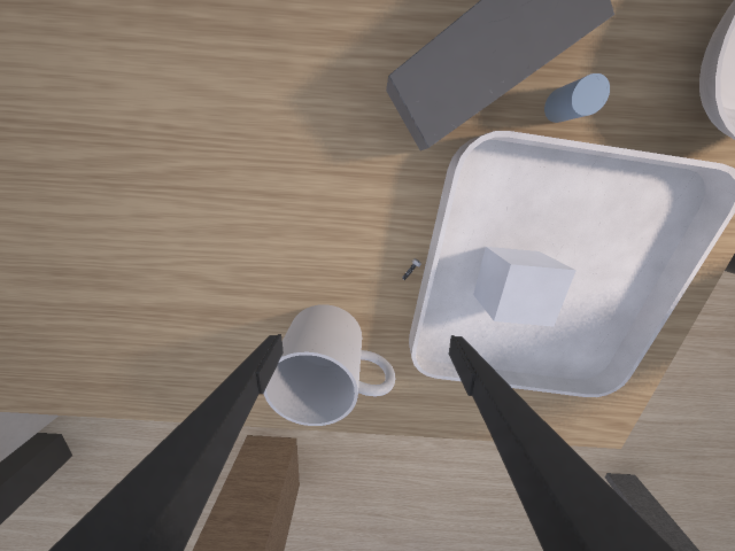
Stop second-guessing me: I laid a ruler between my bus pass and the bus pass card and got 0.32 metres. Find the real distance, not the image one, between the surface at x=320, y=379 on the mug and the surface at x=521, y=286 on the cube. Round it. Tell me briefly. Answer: approx 0.22 metres
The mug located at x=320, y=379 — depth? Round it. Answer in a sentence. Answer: The depth is 0.3 metres.
